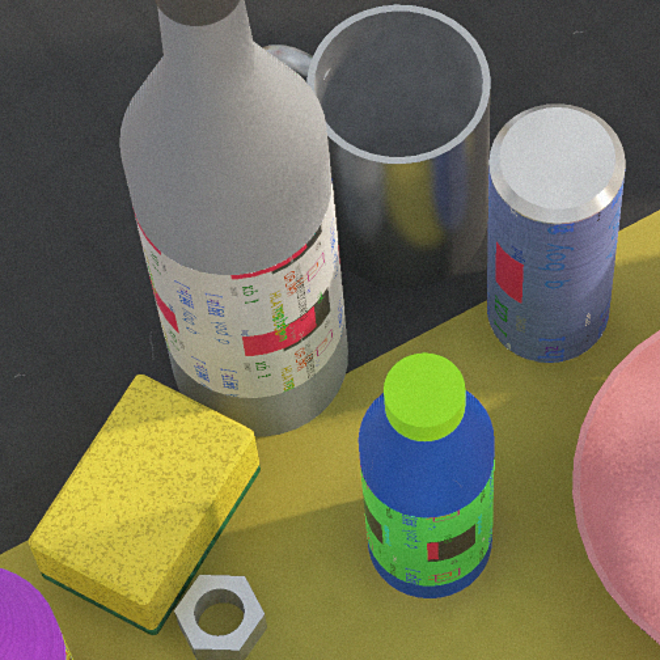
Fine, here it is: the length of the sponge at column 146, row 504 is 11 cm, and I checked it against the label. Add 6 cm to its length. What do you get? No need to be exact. 17 cm
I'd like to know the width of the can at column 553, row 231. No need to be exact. 6 cm
